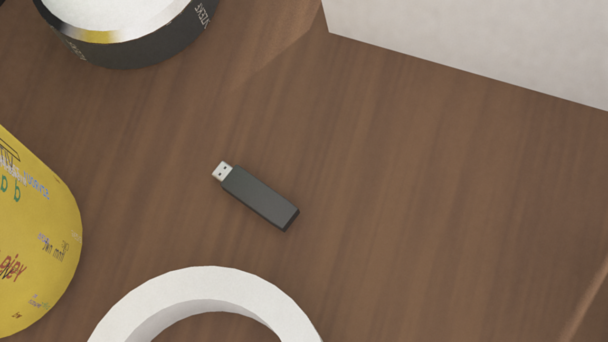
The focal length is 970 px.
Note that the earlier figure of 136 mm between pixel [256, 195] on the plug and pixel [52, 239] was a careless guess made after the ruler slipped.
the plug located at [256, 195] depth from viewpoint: 414 mm
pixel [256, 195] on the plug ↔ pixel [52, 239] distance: 87 mm
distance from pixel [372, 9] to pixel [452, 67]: 49 mm
